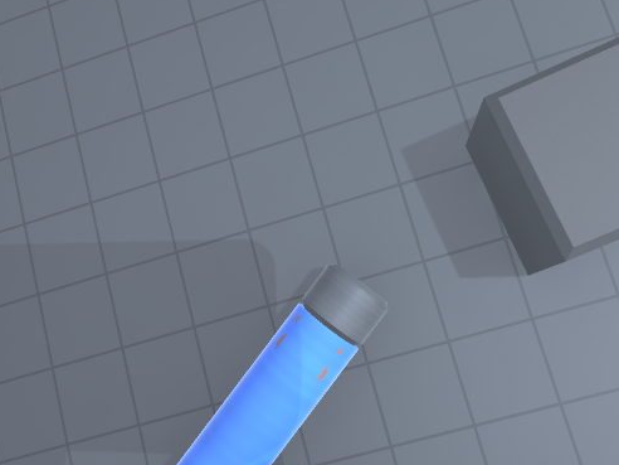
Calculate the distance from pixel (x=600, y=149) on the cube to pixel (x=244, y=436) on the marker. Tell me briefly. The distance is about 7.5 cm.
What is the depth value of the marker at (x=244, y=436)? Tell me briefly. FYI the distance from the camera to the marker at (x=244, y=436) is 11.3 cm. You said it's 11.3 cm.
